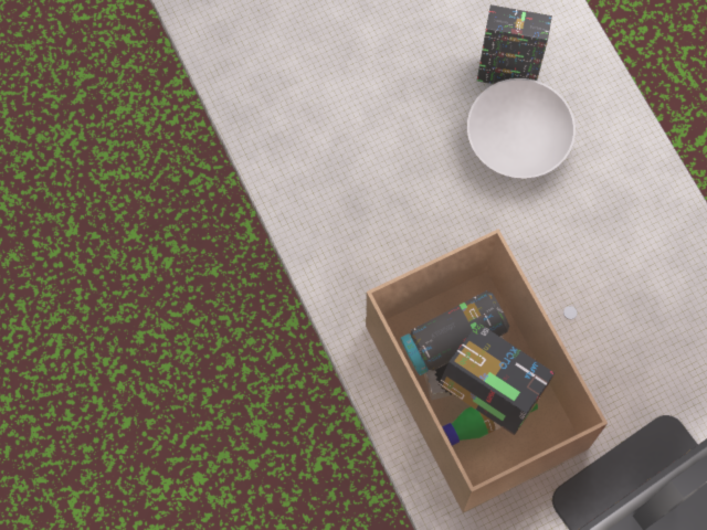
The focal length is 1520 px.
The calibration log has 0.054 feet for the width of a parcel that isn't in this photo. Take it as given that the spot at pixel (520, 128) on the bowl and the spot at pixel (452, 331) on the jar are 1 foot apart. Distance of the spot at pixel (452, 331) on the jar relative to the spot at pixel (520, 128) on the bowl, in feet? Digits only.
1
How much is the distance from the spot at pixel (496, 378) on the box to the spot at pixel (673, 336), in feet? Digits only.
0.9
